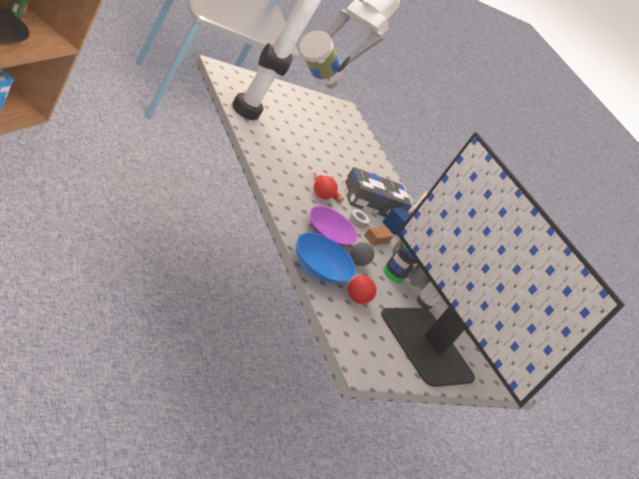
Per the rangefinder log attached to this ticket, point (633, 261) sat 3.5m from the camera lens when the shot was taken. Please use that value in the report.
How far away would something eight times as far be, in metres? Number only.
28

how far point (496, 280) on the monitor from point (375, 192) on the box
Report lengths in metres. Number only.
0.38

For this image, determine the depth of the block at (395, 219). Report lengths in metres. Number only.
1.64

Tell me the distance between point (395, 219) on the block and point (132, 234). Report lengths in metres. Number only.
0.65

